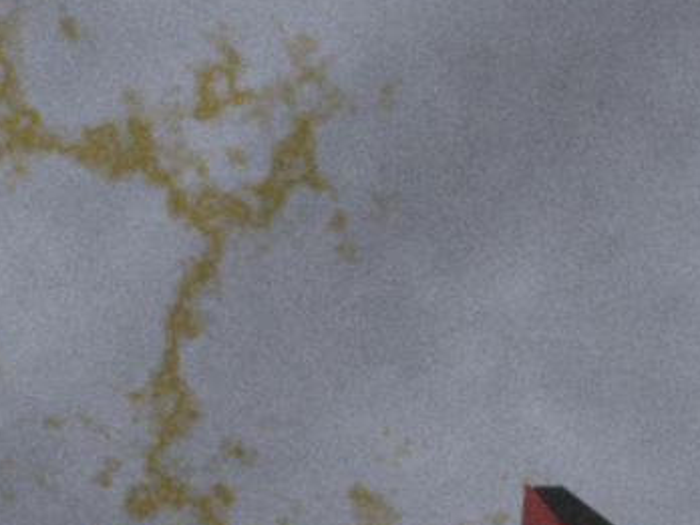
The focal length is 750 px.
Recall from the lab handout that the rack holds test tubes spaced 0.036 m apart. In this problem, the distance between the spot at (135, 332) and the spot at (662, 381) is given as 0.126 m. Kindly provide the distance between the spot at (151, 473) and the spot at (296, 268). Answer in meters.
0.062

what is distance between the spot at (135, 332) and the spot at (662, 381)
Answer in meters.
0.126

